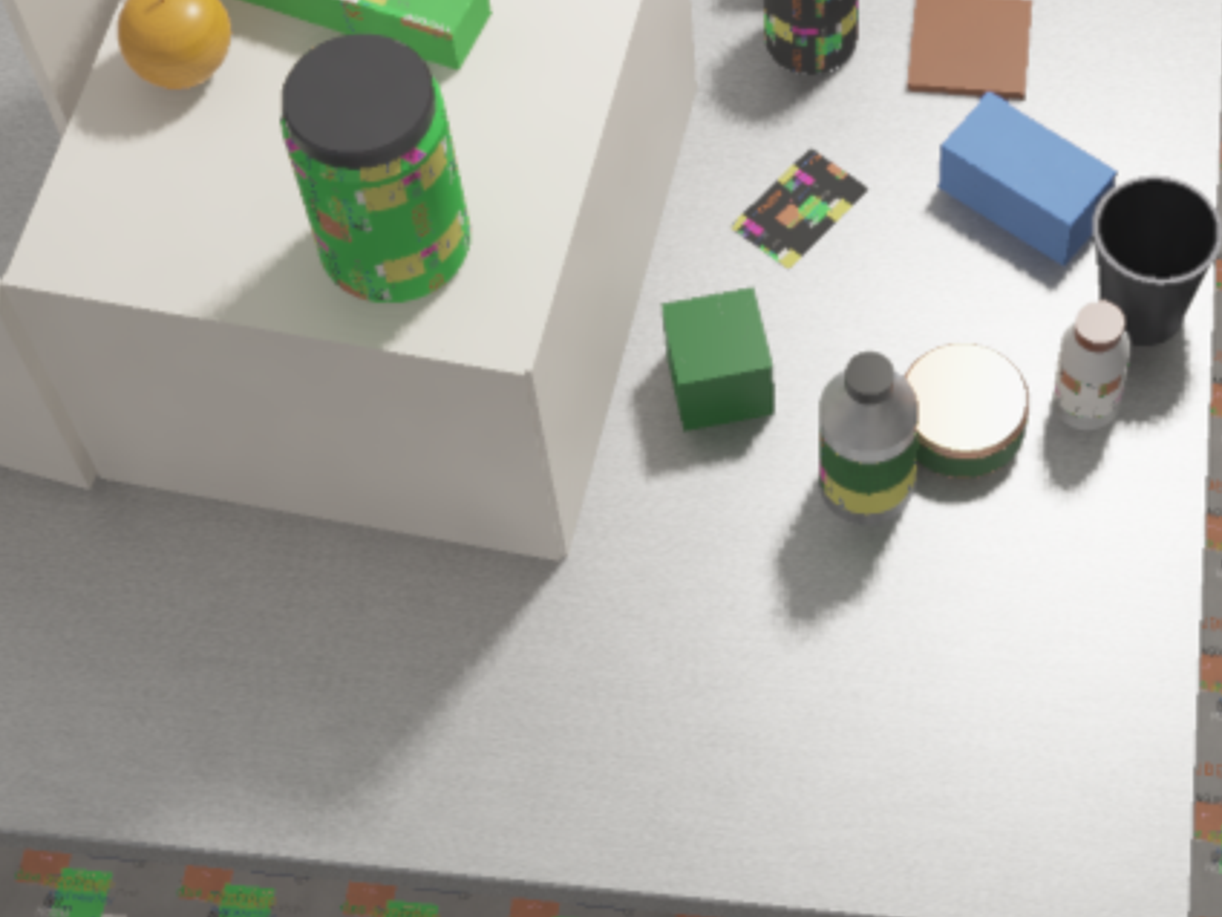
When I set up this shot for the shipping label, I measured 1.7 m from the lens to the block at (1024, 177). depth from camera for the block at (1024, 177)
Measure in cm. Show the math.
Depth: about 170.0 cm (from the question)
Answer: 170.0 cm
